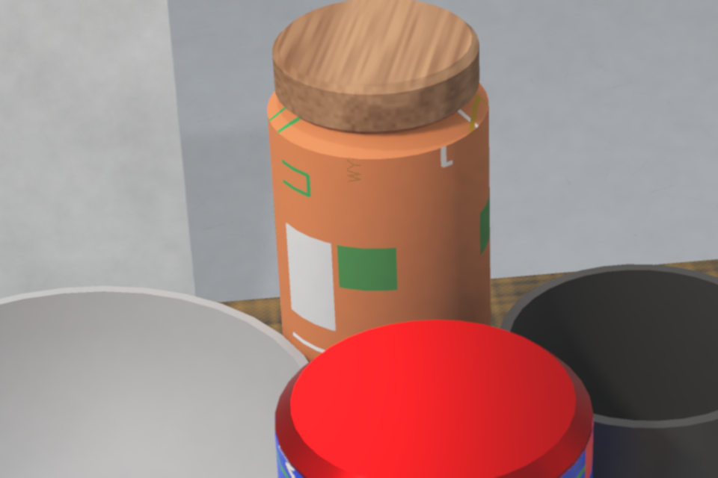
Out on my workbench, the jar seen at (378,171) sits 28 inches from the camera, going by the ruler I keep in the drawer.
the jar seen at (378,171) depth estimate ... 28 inches
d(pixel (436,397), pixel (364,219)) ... 4 inches
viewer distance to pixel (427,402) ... 24 inches
